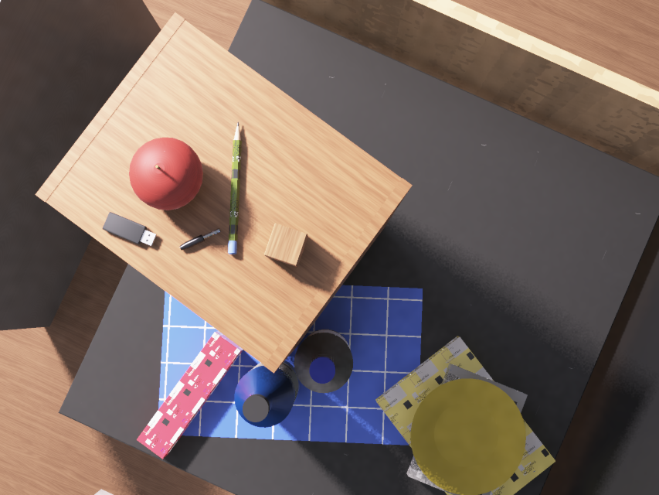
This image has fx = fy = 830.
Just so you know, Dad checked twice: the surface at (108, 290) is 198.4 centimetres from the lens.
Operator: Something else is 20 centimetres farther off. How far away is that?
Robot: 218.4 centimetres
